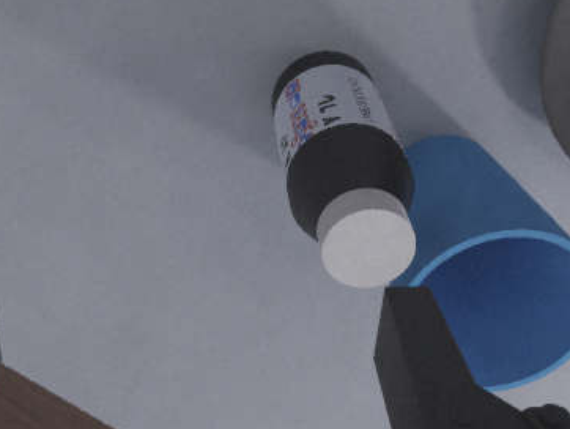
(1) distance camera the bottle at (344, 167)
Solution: 29.2 centimetres
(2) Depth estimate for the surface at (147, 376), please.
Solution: 44.9 centimetres
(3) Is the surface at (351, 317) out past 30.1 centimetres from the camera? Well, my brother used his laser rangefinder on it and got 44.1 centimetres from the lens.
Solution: Yes
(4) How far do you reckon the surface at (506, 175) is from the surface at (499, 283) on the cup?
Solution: 4.9 centimetres
